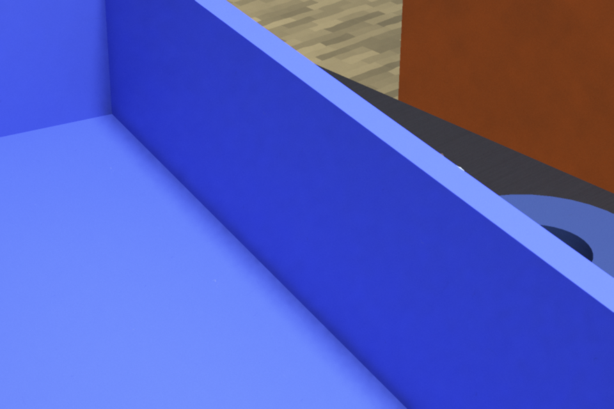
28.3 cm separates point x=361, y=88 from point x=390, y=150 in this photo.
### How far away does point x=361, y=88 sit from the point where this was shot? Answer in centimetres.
73.9

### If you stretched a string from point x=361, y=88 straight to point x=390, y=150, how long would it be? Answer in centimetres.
28.3

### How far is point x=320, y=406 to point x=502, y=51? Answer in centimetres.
65.6

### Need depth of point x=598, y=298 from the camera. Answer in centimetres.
37.9

